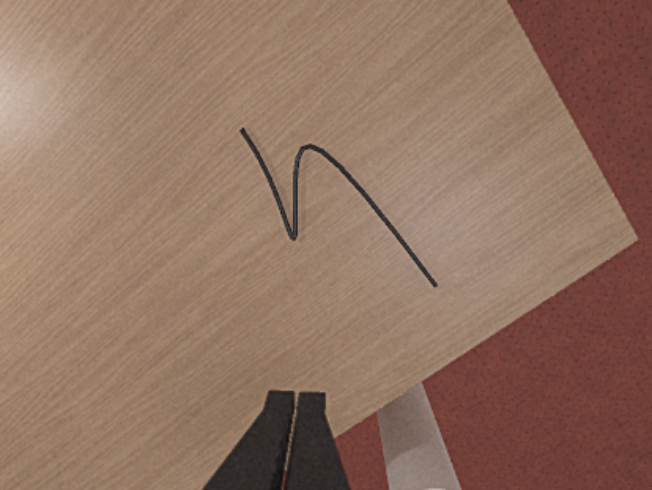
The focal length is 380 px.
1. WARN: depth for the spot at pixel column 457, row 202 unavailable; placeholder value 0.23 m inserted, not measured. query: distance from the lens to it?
0.36 m.
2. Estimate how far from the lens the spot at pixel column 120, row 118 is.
0.349 m.
